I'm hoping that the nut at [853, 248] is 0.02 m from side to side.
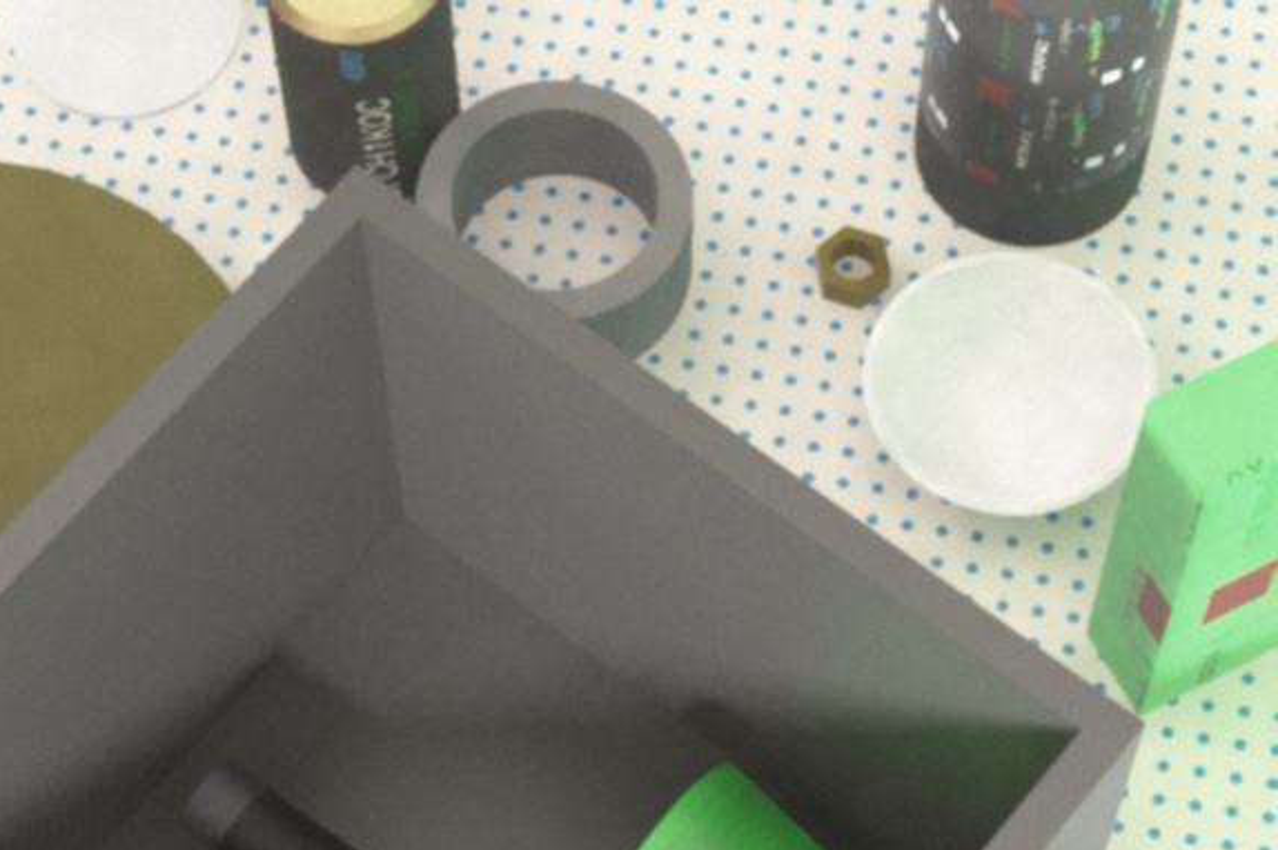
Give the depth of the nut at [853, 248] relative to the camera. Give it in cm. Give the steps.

Physical size ≈ 2.7 cm
Edge pixels: (817, 276), (886, 259)
Size in pixels = √((886 − 817)² + (276 − 259)²) = 71 px
Focal length ≈ 3690 px
Depth = focal length × physical size ÷ size in pixels = 3690 × 2.7 ÷ 71 = 140.3 cm
